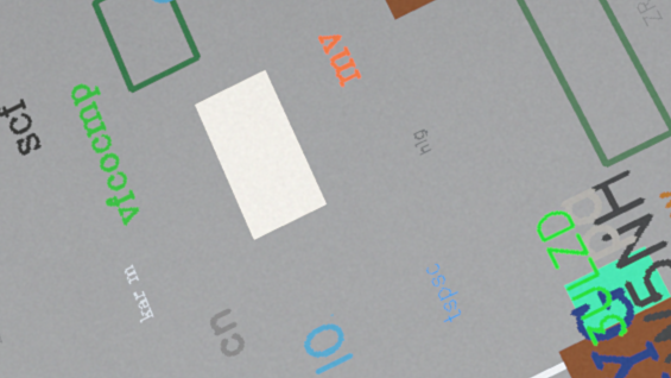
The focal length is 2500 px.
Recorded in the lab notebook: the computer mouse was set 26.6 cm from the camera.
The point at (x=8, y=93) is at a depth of 37.4 cm.
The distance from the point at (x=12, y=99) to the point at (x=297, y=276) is 5.4 cm.
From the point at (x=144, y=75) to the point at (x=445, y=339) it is 6.3 cm.
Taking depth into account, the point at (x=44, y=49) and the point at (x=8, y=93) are 0.9 cm apart.
